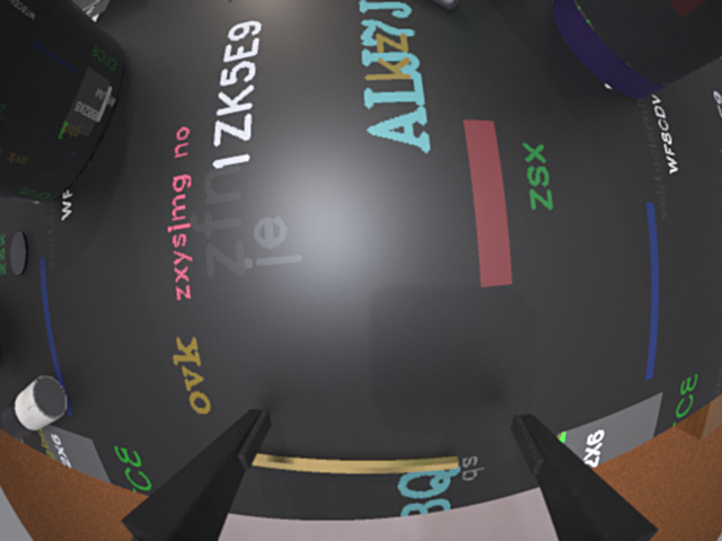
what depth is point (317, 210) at 0.081 m.
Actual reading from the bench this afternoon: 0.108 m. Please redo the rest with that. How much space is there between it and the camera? 0.108 m.
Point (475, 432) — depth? 0.108 m.
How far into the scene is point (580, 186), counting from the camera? 0.104 m.
